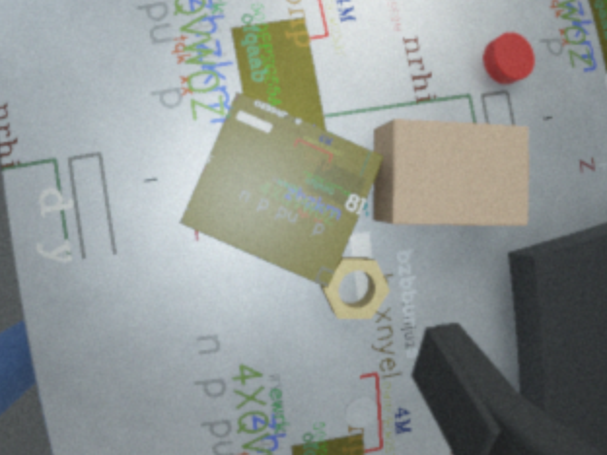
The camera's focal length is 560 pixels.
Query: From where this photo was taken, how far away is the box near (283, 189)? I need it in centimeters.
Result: 33.4 cm
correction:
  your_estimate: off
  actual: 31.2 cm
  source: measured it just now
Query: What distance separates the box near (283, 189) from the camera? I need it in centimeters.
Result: 31.2 cm
